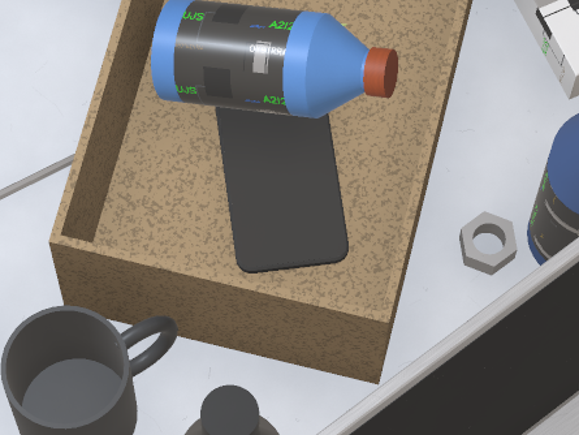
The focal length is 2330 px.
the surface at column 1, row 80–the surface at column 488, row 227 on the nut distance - 33 centimetres
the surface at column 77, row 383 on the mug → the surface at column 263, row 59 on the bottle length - 23 centimetres
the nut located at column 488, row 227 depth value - 145 centimetres
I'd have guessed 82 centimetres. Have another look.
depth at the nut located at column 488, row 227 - 145 centimetres
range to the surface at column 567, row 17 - 147 centimetres
